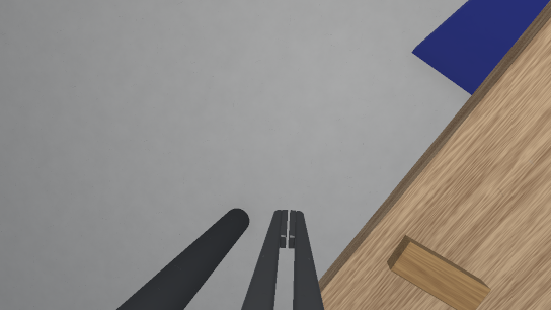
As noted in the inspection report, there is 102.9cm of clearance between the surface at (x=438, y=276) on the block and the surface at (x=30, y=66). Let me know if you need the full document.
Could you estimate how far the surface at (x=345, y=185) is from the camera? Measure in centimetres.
66.3cm
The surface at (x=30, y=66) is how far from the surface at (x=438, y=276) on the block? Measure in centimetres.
102.9cm
